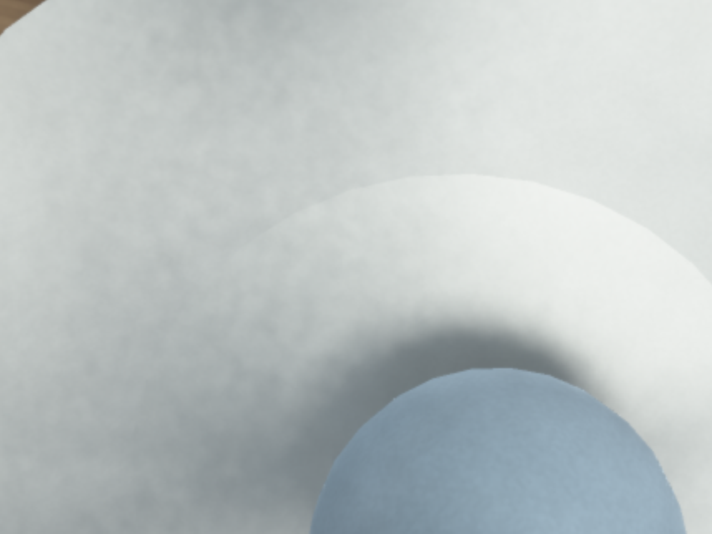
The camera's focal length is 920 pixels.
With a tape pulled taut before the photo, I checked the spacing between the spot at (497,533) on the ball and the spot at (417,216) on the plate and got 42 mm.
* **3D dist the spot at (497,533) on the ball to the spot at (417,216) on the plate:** 42 mm
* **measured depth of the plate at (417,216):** 109 mm
